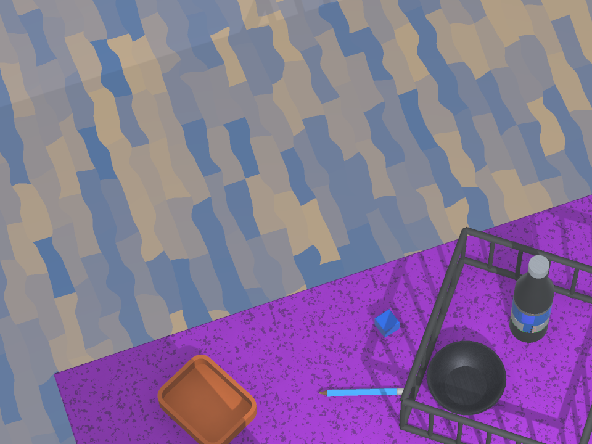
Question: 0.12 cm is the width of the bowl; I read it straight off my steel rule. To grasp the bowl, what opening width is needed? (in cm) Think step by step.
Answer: 0.12 cm can't be right, so I'll go by the picture.
Distance ≈ 340.8 cm
Edge pixels: (439, 404), (493, 351)
Size in pixels = sqrt((493 - 439)^2 + (404 - 351)^2) = 76 px
Focal length ≈ 2230 px
Real size = distance * size in pixels / focal length = 340.8 * 76 / 2230 = 11.6 cm
